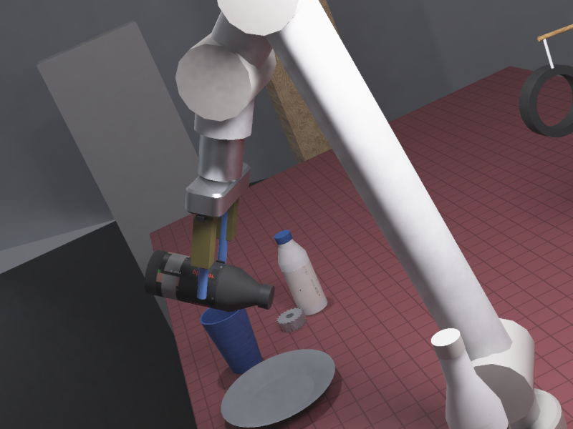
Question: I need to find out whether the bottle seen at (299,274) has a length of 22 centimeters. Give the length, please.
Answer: About 16 centimeters

